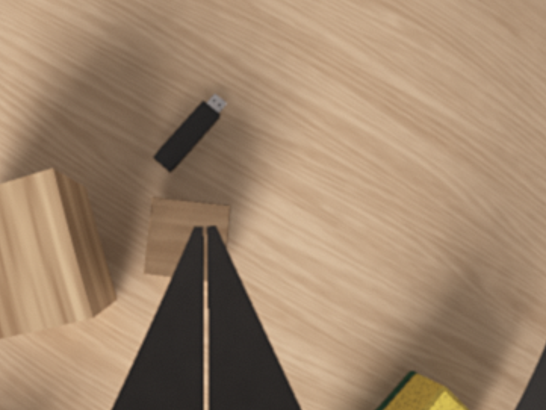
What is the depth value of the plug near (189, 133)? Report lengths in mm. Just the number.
211
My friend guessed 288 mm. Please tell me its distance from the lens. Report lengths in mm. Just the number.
211
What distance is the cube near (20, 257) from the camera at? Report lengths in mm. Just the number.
146
